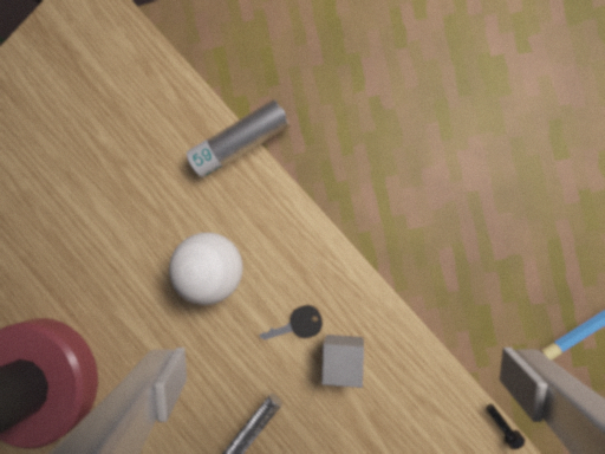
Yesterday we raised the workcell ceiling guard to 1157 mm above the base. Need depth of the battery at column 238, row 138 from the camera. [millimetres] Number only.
268
